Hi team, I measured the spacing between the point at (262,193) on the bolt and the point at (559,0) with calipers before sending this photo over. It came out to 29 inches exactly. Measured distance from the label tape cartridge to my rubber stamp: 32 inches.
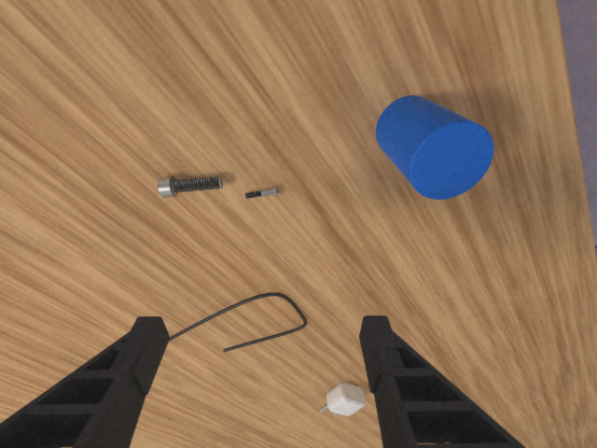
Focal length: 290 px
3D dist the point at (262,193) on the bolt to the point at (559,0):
29 inches
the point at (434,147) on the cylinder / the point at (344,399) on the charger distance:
11.2 inches
